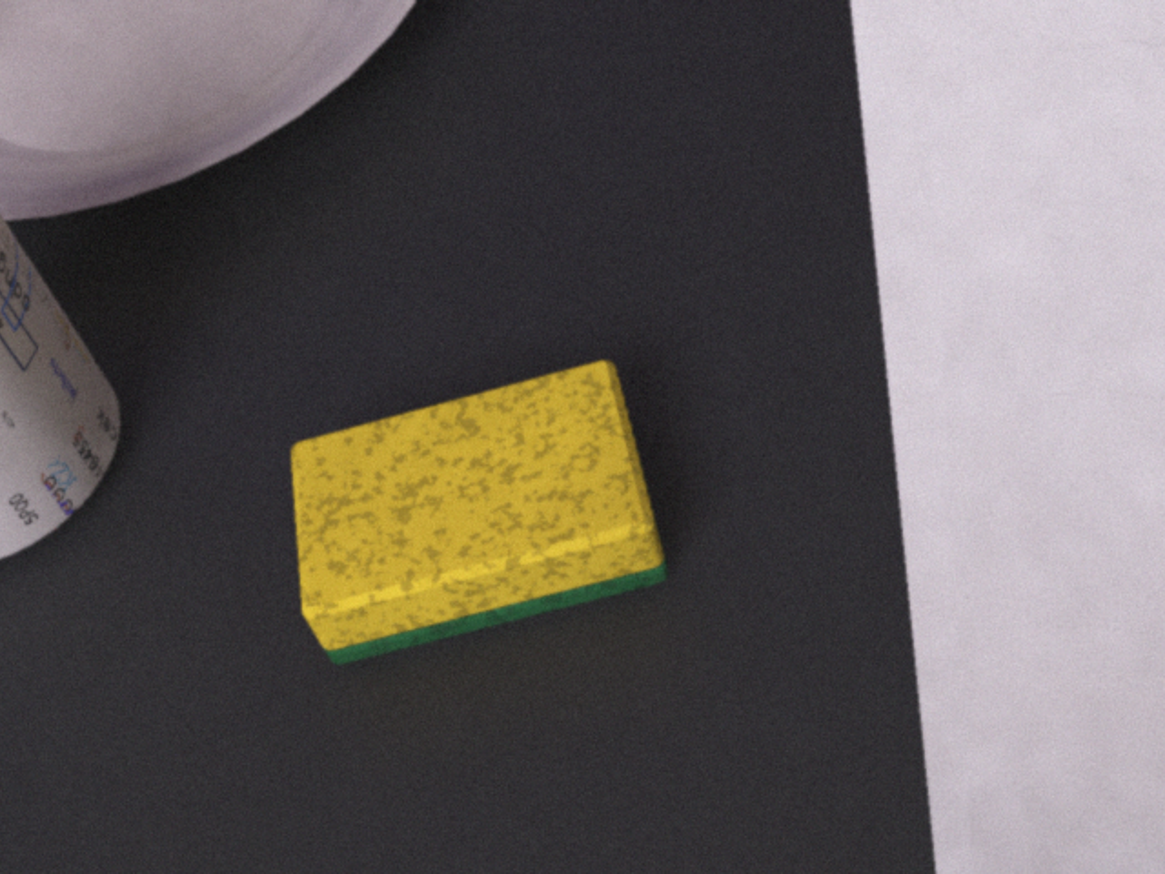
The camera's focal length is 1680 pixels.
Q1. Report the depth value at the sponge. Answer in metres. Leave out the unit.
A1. 0.415

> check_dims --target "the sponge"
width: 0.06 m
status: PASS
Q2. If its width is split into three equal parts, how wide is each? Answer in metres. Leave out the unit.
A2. 0.02

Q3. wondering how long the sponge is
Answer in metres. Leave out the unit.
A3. 0.088

